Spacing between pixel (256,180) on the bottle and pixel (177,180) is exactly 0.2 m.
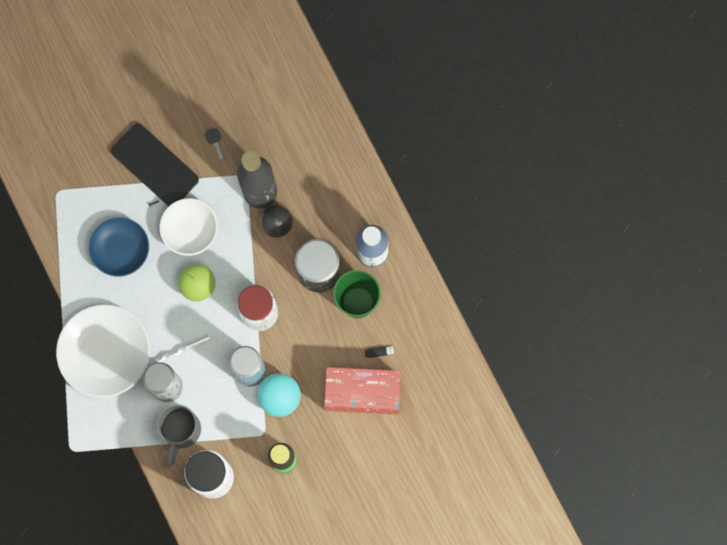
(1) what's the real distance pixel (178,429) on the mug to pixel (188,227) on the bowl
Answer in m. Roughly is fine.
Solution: 0.3
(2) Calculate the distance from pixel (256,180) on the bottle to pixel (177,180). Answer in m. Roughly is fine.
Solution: 0.2
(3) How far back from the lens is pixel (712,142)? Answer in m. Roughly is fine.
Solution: 3.6
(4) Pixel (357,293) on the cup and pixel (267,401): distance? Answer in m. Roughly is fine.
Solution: 0.2
